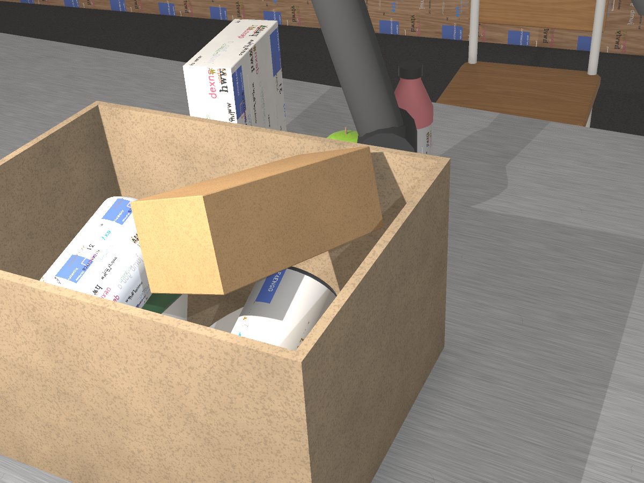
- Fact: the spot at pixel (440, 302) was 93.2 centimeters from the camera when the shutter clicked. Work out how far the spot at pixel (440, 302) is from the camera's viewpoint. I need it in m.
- 0.932 m.
